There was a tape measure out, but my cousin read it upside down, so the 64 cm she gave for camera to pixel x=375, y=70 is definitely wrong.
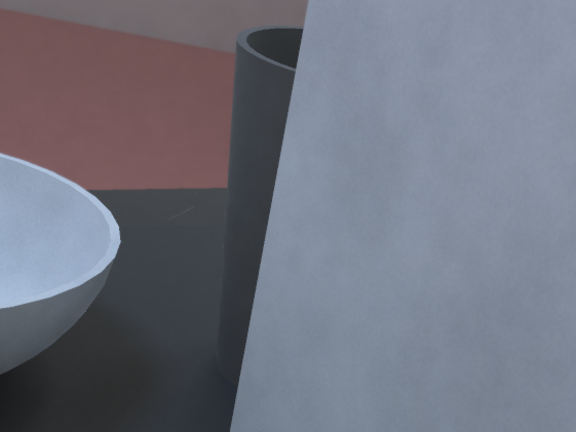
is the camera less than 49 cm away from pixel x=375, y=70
Yes
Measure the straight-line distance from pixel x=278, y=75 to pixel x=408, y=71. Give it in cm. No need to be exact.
Straight line: 9 cm.
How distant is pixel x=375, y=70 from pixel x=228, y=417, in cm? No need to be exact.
My estimate is 14 cm.
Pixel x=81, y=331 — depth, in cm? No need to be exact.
Close to 45 cm.
